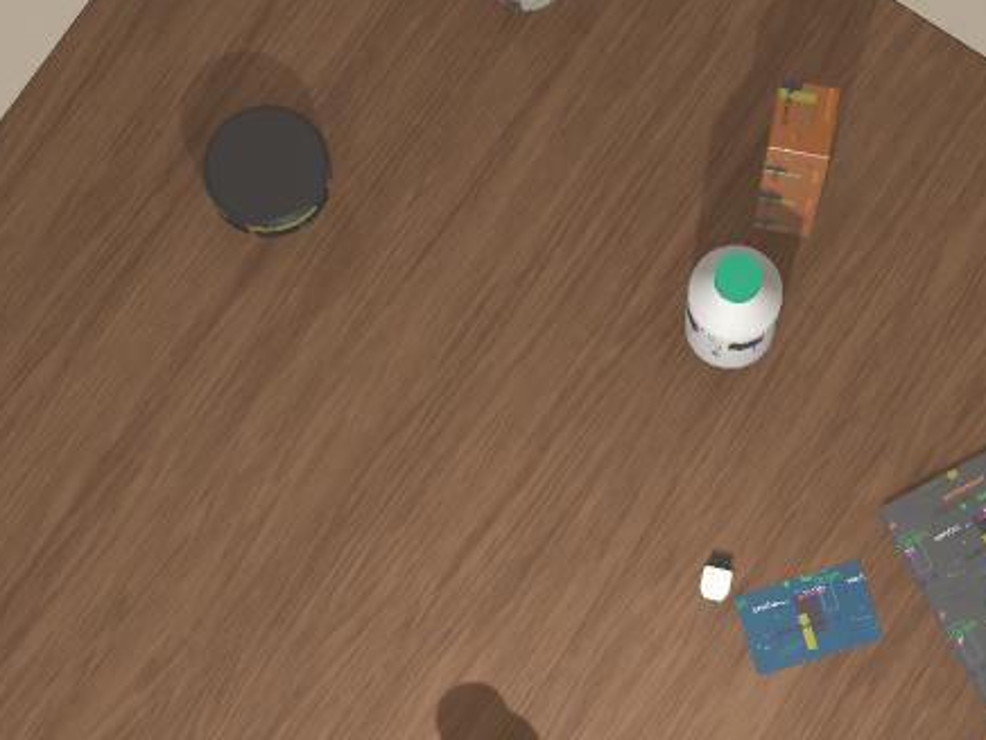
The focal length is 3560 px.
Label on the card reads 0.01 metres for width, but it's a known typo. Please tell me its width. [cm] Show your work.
Distance from the camera ~ 231.9 cm
Opposite edges: (796, 577), (820, 657)
Span in the image = sqrt((820 - 796)**2 + (657 - 577)**2) = 84 px
Physical span = distance from the camera * span in the image / focal length = 231.9 * 84 / 3560 = 5.5 cm
